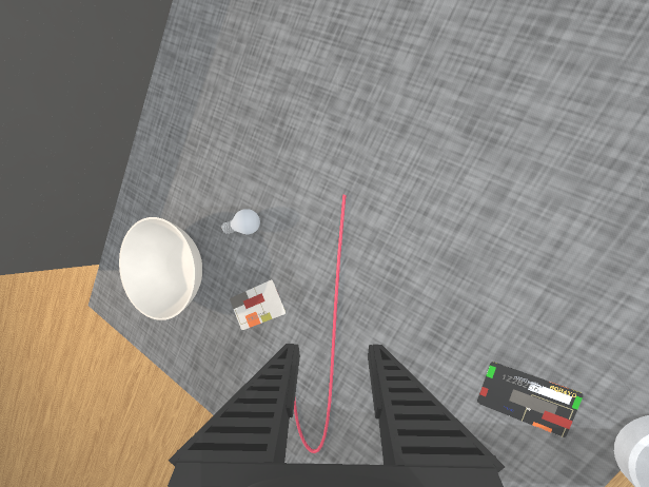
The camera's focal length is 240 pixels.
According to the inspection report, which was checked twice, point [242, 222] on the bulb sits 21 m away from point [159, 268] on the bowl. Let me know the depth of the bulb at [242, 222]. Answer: 32.9 centimeters.
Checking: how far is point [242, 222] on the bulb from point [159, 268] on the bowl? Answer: Roughly 21 centimeters. The 21 m figure must have the wrong number or unit.
